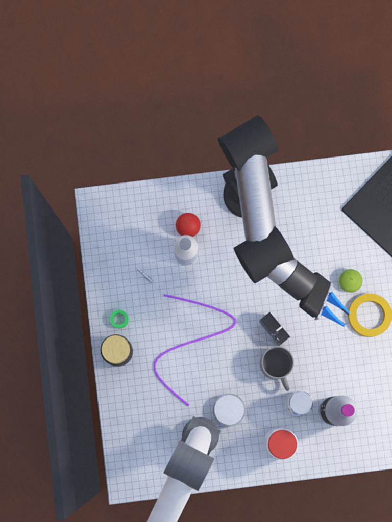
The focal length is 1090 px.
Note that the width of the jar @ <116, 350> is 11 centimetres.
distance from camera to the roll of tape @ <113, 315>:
381 centimetres
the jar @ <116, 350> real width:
11 centimetres
